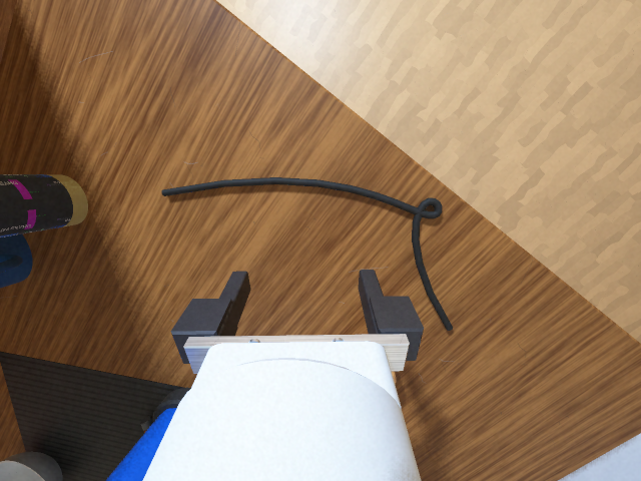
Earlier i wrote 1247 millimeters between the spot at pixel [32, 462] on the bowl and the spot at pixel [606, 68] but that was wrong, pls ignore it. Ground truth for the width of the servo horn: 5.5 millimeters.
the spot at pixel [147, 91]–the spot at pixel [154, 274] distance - 183 millimeters
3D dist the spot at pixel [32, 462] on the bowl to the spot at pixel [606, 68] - 1636 millimeters
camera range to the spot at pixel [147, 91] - 234 millimeters
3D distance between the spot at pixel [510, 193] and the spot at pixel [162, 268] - 1107 millimeters
